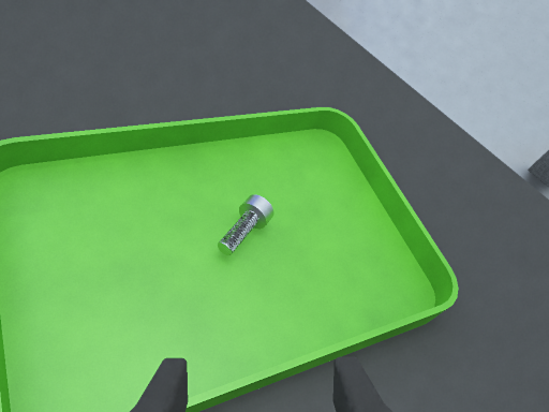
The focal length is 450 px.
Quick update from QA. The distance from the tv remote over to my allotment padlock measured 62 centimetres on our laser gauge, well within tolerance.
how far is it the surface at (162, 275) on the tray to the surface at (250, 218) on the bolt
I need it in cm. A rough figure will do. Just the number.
7
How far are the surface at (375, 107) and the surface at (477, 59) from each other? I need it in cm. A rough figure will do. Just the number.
215
